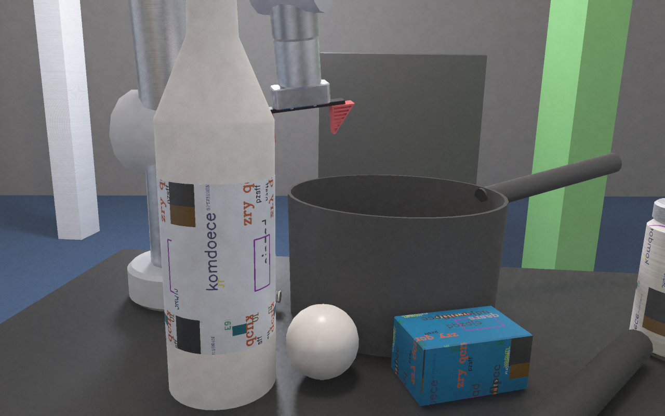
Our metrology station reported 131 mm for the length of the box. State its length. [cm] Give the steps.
Physical size ≈ 13.1 cm (from the question)
There's nothing to calculate: the length is 13.1 cm.
